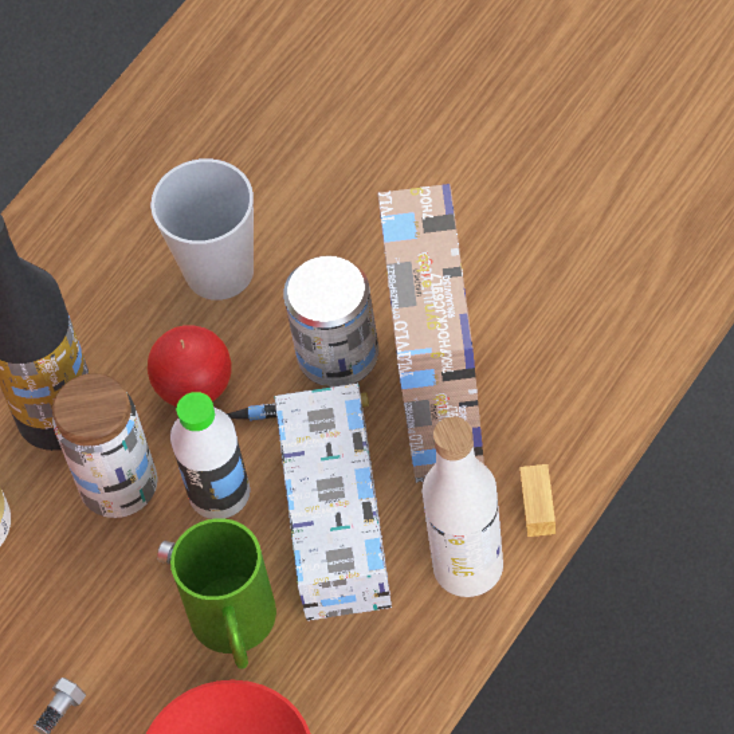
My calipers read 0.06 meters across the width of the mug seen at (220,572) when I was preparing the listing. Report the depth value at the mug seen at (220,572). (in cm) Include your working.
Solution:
Actual size ≈ 6.0 cm (as stated)
Edge pixels: (185, 607), (268, 579)
Size in the image = sqrt((268 - 185)^2 + (607 - 579)^2) = 88 px
Focal length ≈ 2550 px
Depth = focal length * actual size / size in the image = 2550 * 6.0 / 88 = 173.9 cm
